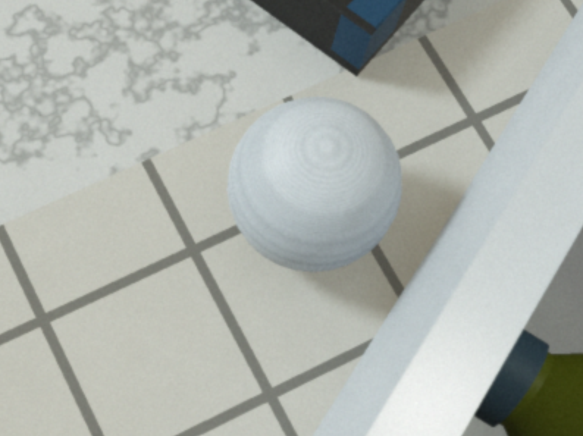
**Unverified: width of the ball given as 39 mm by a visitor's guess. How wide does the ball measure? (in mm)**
Approximately 54 mm

